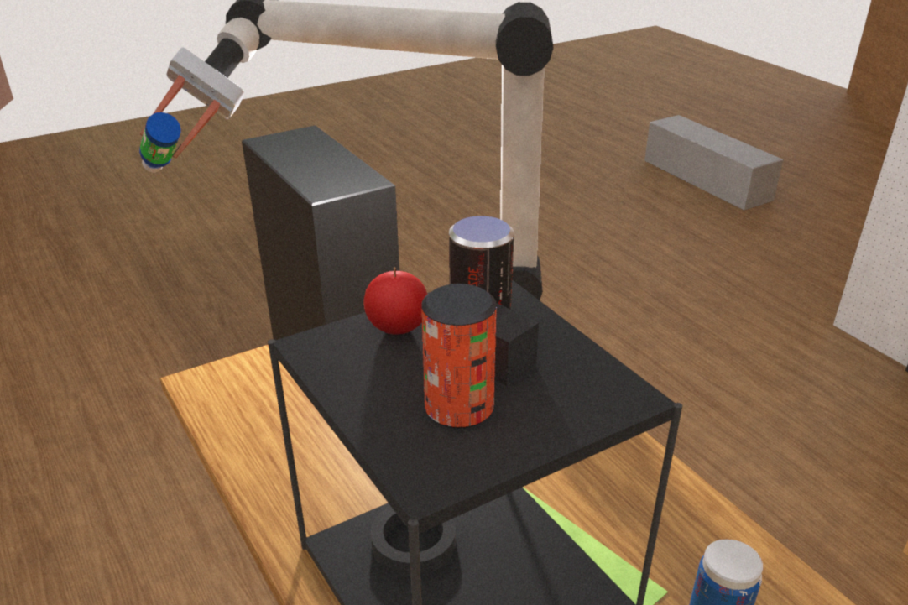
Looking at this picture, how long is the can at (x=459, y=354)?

13.2 cm.

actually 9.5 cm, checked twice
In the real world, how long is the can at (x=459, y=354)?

9.5 cm.

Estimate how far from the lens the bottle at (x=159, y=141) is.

85.7 cm.

